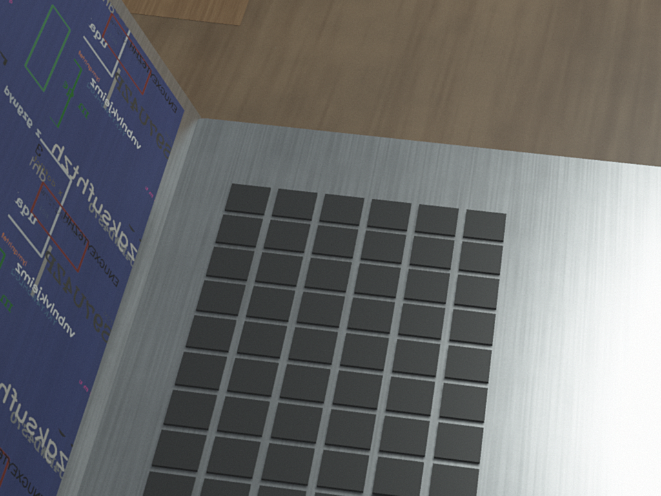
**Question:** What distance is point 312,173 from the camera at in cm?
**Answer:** 71.2 centimetres

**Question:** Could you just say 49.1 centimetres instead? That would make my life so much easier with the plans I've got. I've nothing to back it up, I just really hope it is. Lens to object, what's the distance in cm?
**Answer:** 71.2 centimetres

